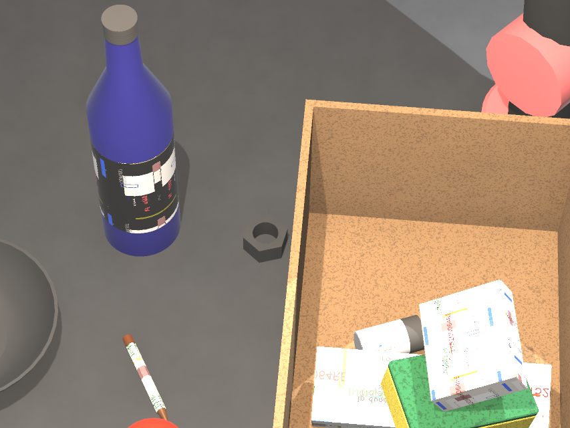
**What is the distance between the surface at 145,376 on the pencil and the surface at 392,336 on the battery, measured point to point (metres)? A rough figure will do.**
The straight-line distance between the surface at 145,376 on the pencil and the surface at 392,336 on the battery is 0.2 meters.

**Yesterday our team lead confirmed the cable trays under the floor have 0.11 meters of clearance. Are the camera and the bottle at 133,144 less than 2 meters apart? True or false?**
true

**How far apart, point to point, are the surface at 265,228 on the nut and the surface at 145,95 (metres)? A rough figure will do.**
Measured point to point, the surface at 265,228 on the nut and the surface at 145,95 are 0.2 meters apart.

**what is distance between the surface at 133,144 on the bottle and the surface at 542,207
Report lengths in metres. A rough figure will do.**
Going straight from the surface at 133,144 on the bottle to the surface at 542,207 covers 0.4 meters.

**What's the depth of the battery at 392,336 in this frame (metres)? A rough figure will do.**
The distance from the camera to the battery at 392,336 is 1.5 meters.

